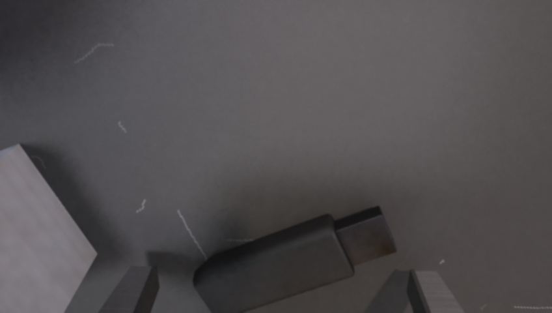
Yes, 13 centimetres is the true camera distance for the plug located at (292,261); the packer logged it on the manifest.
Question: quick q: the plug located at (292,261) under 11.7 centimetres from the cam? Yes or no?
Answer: No

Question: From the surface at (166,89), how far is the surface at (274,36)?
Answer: Approximately 3.1 centimetres

